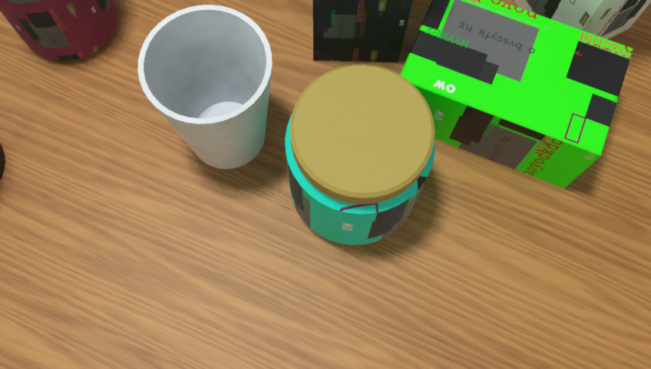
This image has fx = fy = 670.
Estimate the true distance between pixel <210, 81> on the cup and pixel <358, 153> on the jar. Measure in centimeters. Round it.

14cm

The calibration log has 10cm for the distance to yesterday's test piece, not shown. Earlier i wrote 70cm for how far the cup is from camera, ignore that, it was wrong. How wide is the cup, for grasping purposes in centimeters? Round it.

9cm

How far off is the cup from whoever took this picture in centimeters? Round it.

43cm

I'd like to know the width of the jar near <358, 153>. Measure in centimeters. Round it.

8cm

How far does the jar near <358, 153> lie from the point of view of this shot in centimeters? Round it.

35cm

